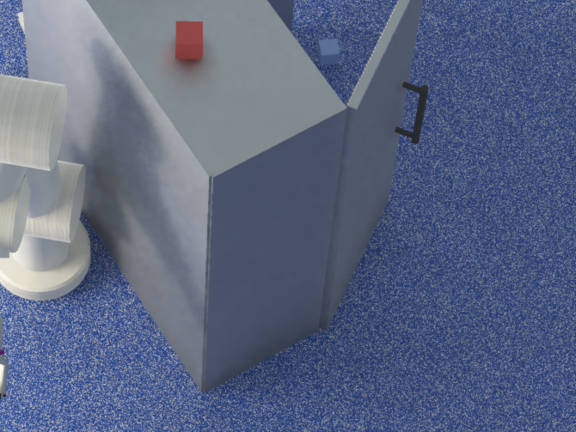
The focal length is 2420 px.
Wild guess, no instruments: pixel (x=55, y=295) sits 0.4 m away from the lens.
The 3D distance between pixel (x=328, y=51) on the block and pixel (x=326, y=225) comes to 0.6 m.
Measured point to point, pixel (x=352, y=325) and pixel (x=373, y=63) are 0.6 m apart.
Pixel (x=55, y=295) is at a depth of 3.5 m.
